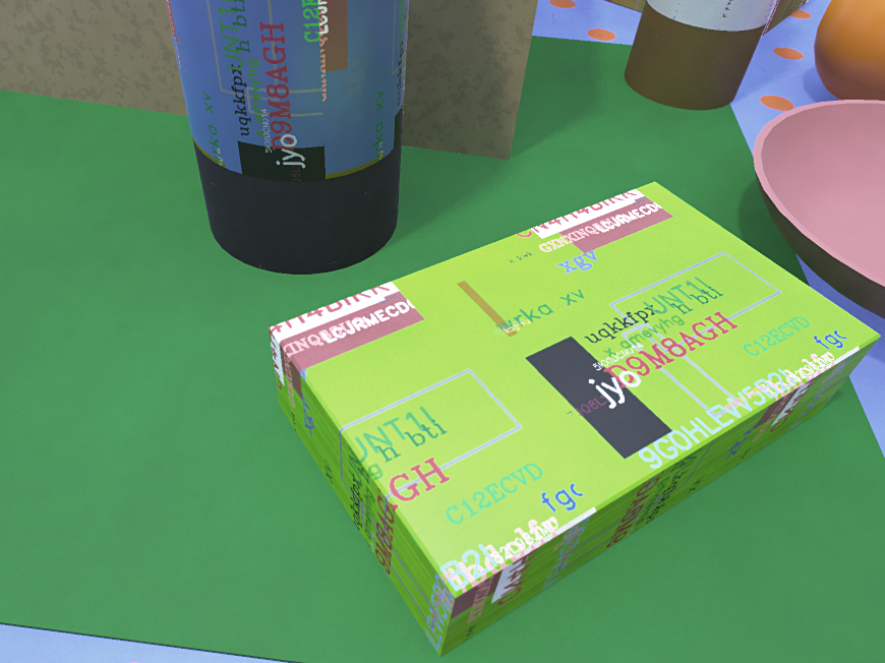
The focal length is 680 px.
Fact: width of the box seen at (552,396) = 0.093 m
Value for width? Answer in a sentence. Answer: No need to estimate: it's 0.093 m.
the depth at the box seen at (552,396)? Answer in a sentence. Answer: The depth is 0.173 m.
